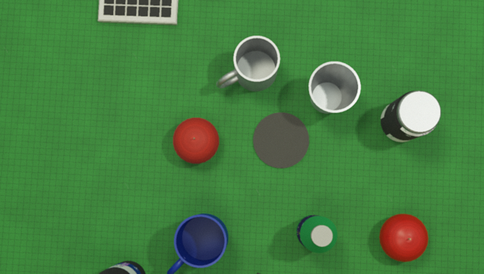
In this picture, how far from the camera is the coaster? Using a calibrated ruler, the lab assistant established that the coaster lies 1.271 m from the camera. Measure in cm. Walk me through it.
Depth ≈ 127.1 cm, as given
So the depth is 127.1 cm.
